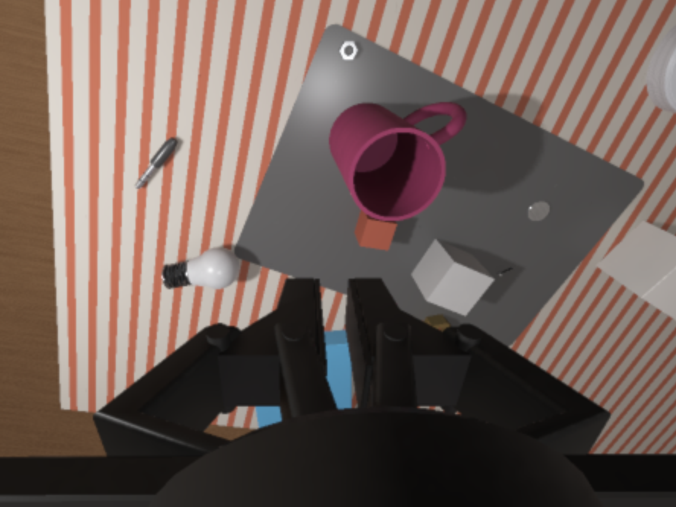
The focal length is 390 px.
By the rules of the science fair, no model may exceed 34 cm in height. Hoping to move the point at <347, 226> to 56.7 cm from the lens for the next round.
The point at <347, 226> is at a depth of 40.6 cm.
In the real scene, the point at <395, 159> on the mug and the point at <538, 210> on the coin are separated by 17.4 cm, point to point.
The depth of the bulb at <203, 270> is 36.5 cm.
